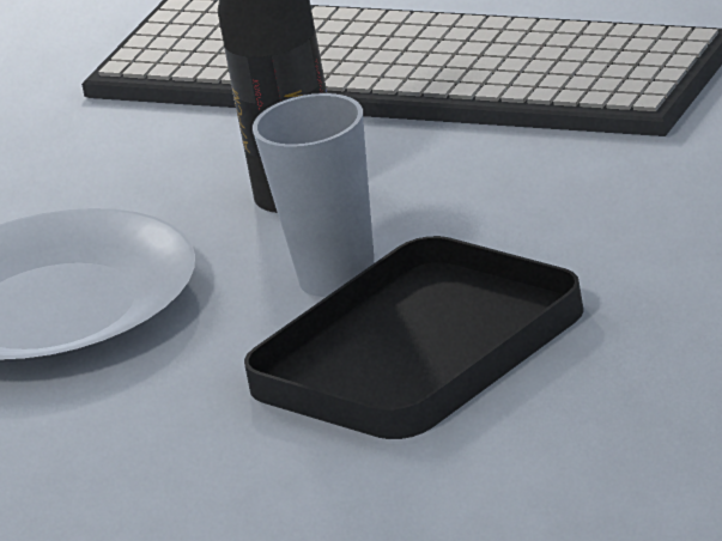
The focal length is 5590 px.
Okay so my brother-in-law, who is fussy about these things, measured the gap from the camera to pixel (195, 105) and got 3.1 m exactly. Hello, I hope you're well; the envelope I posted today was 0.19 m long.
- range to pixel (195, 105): 3.1 m
